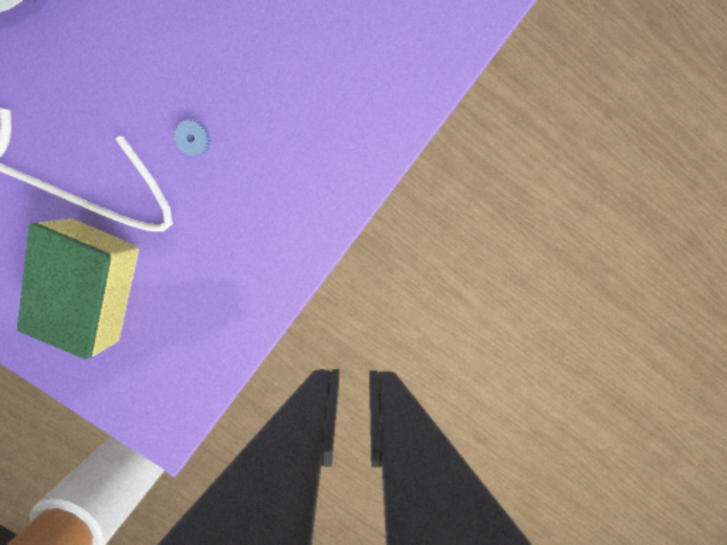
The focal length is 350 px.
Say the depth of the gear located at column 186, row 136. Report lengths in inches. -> Seen from the camera, the gear located at column 186, row 136 lies at a depth of 10.8 inches.
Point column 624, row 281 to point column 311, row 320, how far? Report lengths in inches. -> From point column 624, row 281 to point column 311, row 320 it is 41.6 inches.
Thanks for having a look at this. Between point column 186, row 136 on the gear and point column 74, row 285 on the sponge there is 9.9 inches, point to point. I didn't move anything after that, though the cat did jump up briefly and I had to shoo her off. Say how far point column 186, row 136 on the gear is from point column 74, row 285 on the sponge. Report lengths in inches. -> The direct distance between point column 186, row 136 on the gear and point column 74, row 285 on the sponge works out to 9.9 inches.
